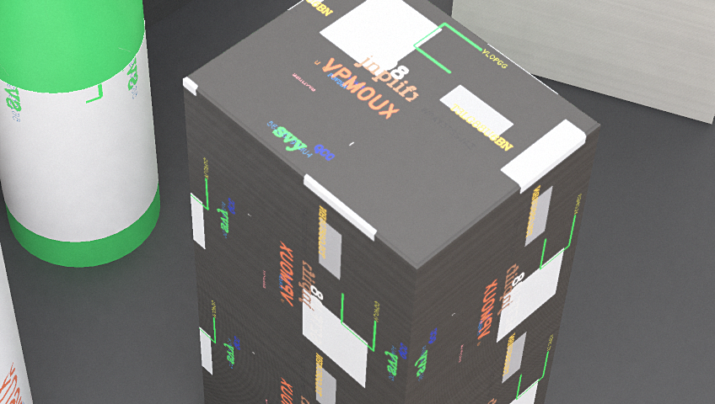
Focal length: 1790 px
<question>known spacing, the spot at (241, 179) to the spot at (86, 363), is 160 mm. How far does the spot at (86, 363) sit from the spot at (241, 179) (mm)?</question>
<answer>160 mm</answer>
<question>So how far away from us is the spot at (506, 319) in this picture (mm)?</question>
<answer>485 mm</answer>
